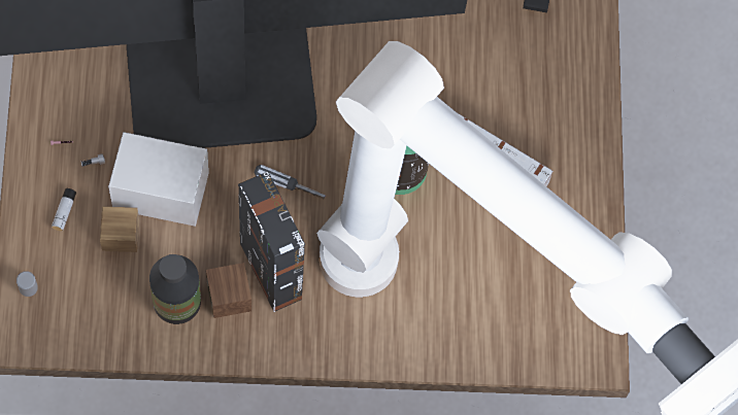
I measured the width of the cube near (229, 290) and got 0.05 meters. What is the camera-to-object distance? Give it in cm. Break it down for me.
Real size = 5.0 cm (your figure)
Edge pixels: (210, 294), (248, 286)
Size in pixels = √((248 − 210)² + (294 − 286)²) = 39 px
Focal length ≈ 2070 px
Depth = focal length × real size / size in pixels = 2070 × 5.0 / 39 = 265.4 cm
